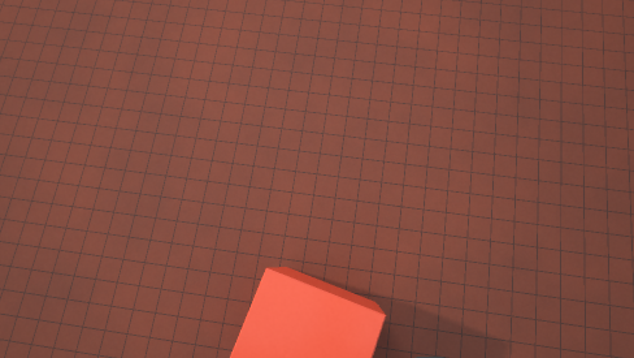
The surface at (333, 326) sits 5.2 in from the camera.
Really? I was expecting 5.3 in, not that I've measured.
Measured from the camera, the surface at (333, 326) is 5.2 in away.
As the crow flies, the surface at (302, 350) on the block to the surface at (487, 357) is 4 in.
